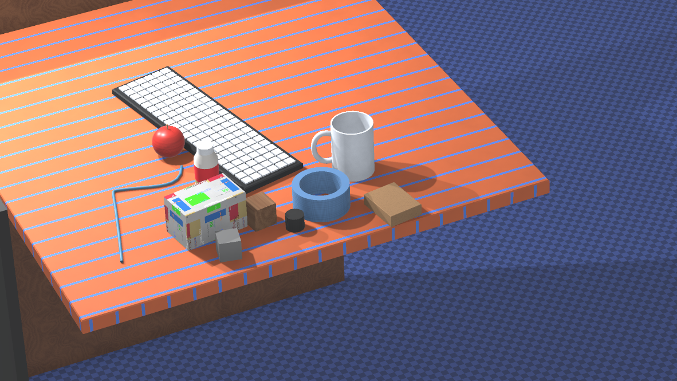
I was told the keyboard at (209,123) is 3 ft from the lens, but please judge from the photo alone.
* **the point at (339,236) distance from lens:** 15 ft
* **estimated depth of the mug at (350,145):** 15.3 ft
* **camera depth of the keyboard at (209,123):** 15.9 ft
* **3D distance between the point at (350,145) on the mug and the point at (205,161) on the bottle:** 0.9 ft
